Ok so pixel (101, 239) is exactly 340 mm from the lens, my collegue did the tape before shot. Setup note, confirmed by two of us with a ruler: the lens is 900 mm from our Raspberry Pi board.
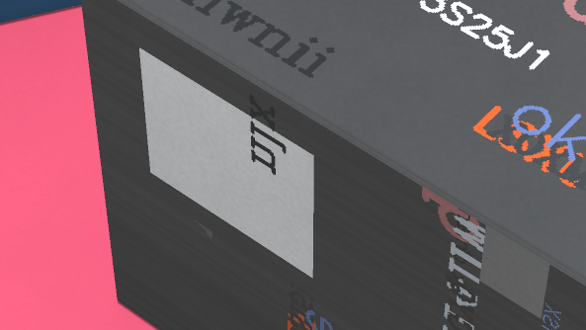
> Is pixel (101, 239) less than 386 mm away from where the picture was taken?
Yes
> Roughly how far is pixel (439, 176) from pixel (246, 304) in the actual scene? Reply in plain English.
62 mm
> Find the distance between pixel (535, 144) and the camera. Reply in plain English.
The depth is 251 mm.
